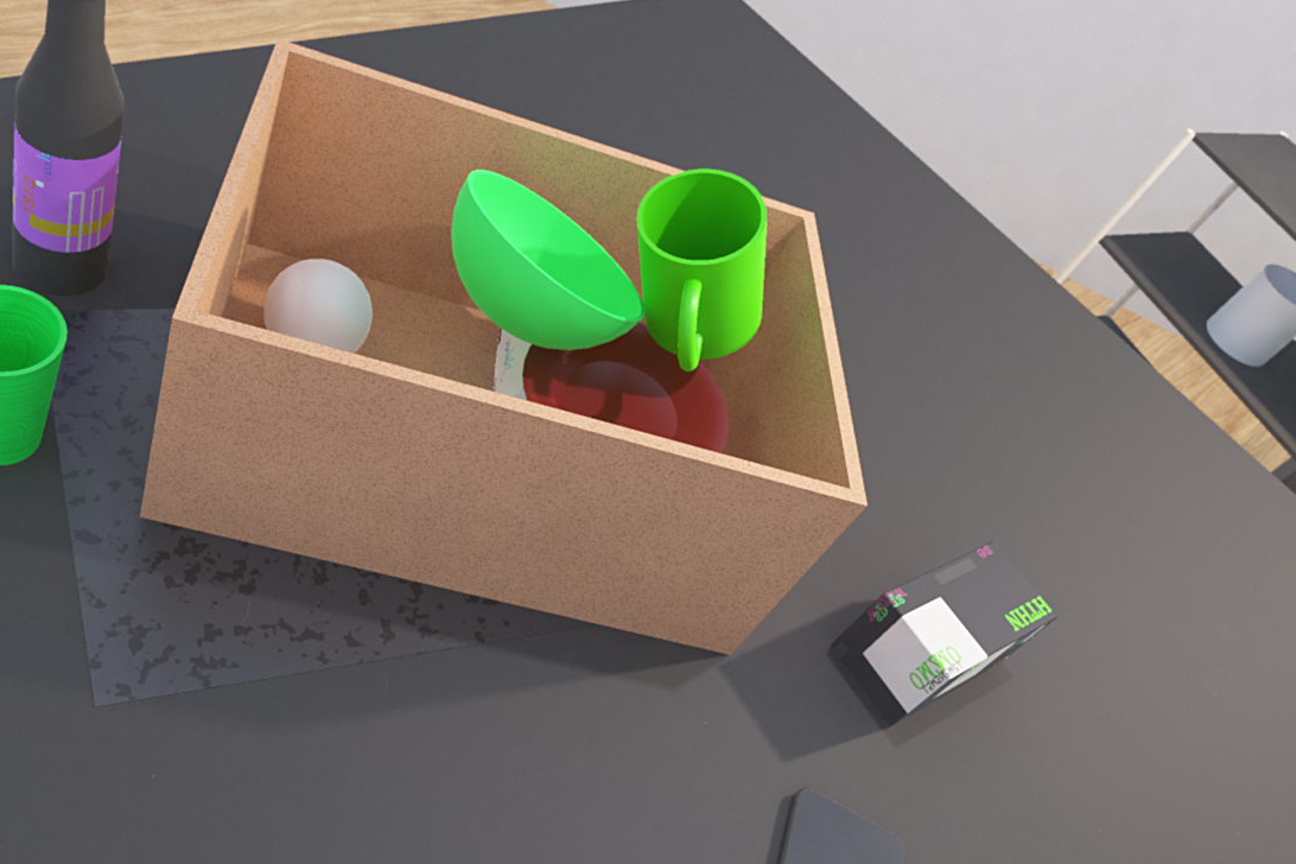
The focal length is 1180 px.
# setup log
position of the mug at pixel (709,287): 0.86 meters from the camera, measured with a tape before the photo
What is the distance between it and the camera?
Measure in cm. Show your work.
Distance from the camera = 86.0 cm (from the question)
No estimate is needed, so the answer is 86.0 cm.
